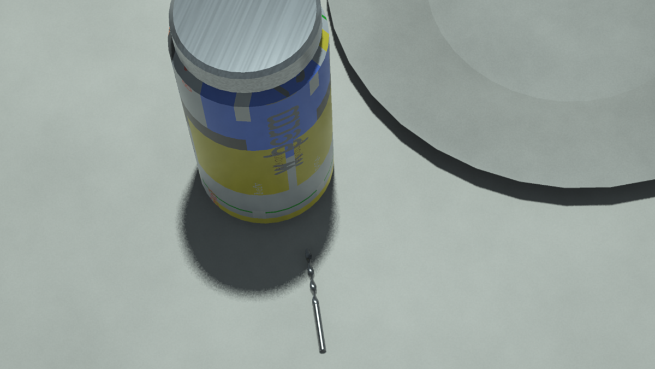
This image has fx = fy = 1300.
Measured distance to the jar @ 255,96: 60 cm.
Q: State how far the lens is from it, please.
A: 60 cm.
